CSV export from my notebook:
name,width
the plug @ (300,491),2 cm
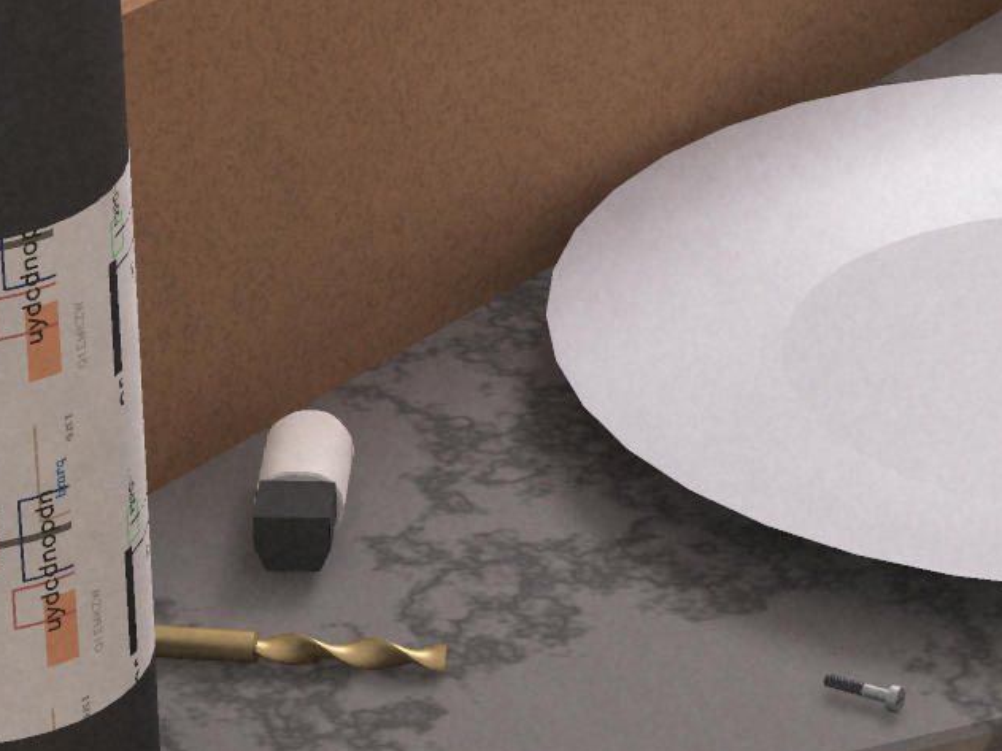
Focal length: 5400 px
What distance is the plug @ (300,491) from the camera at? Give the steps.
Actual size = 2.0 cm (as stated)
Edge pixels: (257, 484), (345, 498)
Size in the image = sqrt((345 - 257)^2 + (498 - 484)^2) = 89 px
Distance = focal length * actual size / size in the image = 5400 * 2.0 / 89 = 121.3 cm
